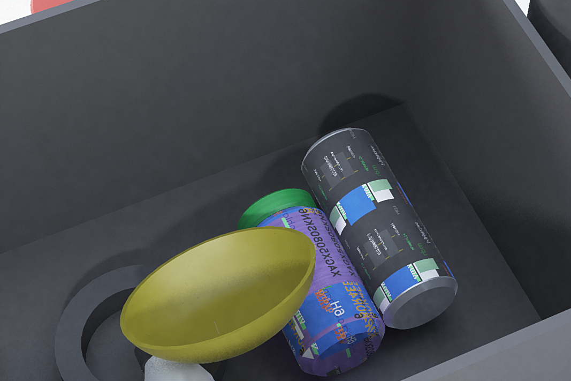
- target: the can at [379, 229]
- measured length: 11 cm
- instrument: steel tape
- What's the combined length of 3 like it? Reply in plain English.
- That comes to 33 cm.
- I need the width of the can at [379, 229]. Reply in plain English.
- 4.1 cm wide.
